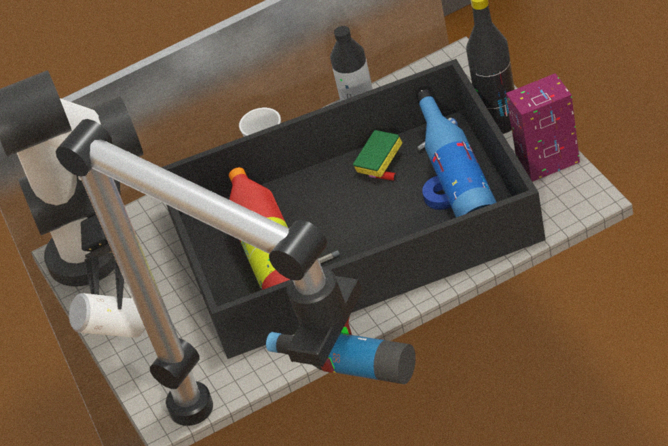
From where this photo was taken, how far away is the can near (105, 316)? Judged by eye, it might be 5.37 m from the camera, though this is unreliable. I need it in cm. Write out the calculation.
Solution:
Physical span ≈ 6.4 cm
Edges: (105, 334), (109, 297)
Apparent span = √((109 − 105)² + (334 − 297)²) = 37 px
Focal length ≈ 1930 px
Depth = focal length × physical span / apparent span = 1930 × 6.4 / 37 = 333.8 cm
